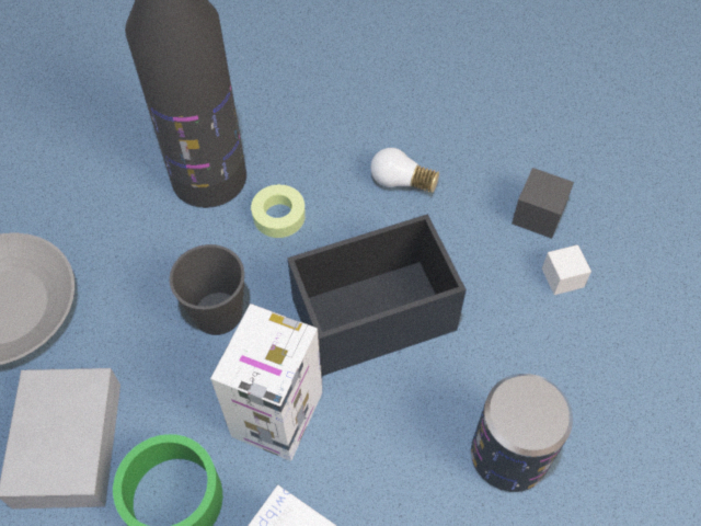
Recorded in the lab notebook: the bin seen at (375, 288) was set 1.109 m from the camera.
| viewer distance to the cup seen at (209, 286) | 1.093 m |
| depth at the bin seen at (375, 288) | 1.109 m |
